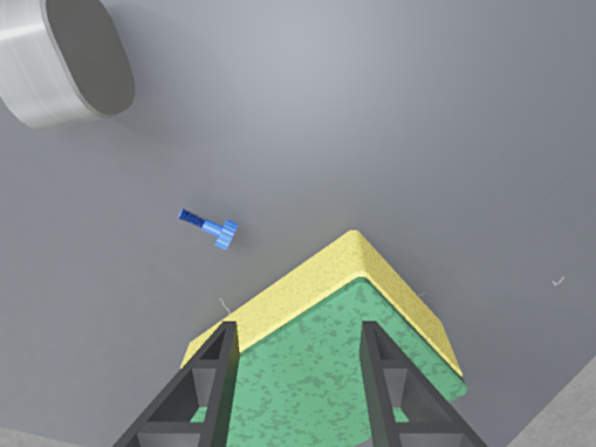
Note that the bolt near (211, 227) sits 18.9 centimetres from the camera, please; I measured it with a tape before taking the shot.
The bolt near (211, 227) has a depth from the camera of 18.9 centimetres.
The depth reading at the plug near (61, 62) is 12.3 centimetres.
